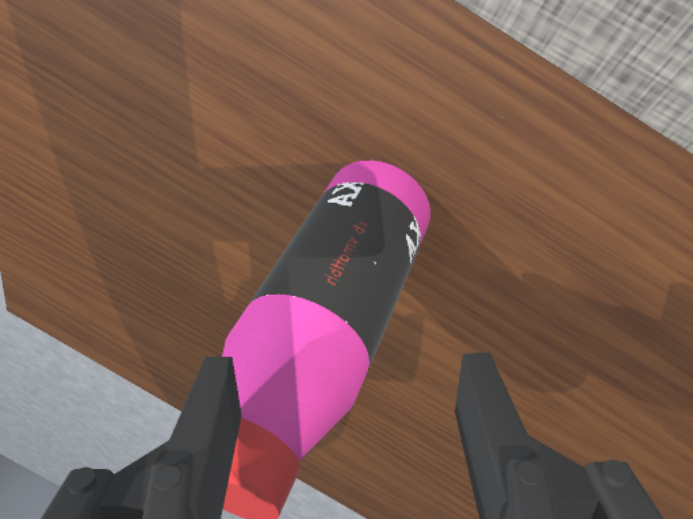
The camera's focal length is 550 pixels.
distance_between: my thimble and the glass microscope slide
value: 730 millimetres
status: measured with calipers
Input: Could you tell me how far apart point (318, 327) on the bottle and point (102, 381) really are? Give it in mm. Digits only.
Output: 2459
